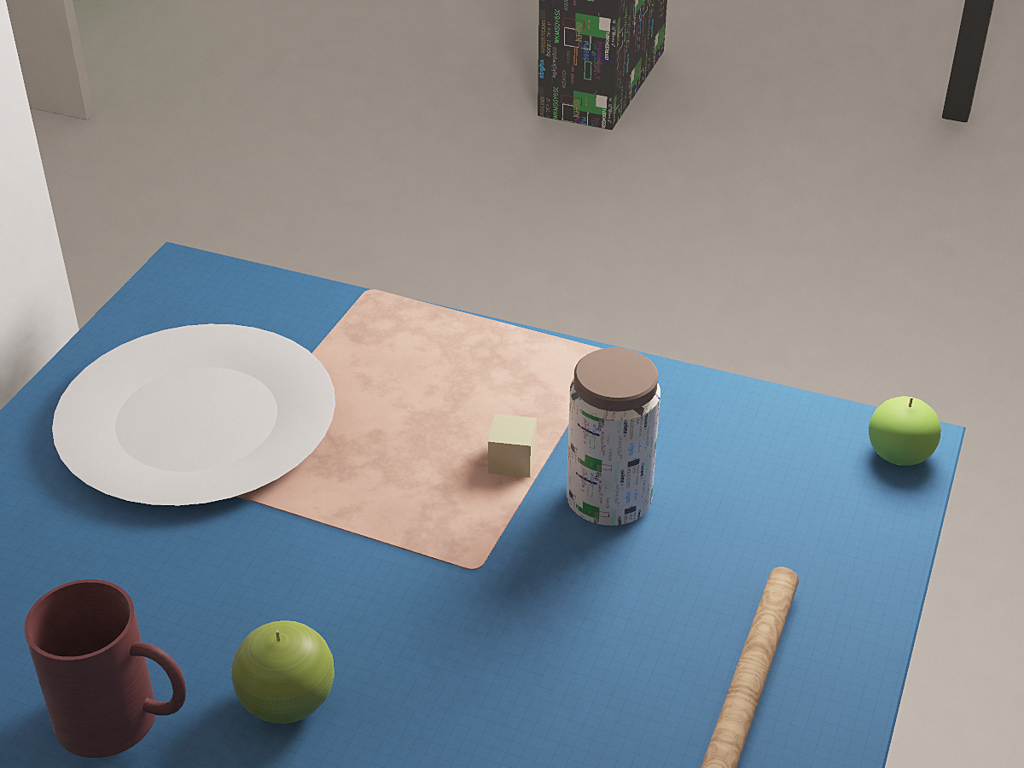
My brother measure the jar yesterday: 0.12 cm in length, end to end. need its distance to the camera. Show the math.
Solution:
0.12 cm can't be right, so I'll go by the picture.
Actual span ≈ 15.6 cm
Edges: (605, 524), (618, 348)
Span in pixels = √((618 - 605)² + (524 - 348)²) = 176 px
Focal length ≈ 1550 px
Depth = focal length × actual span / span in pixels = 1550 × 15.6 / 176 = 137.4 cm
